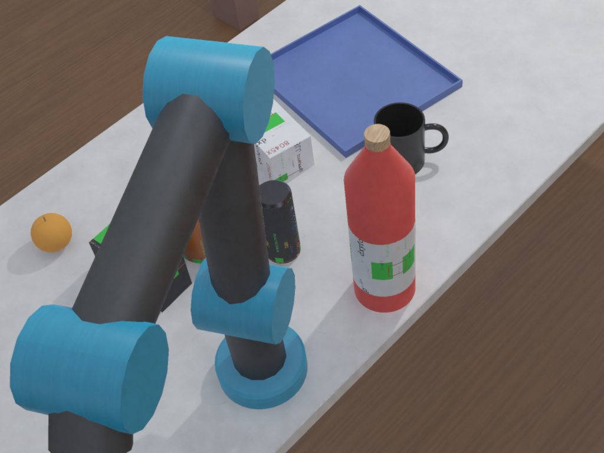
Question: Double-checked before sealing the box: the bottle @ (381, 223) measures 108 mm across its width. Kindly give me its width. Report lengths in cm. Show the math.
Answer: Physical span = 10.8 cm (given)
So the width is 10.8 cm.
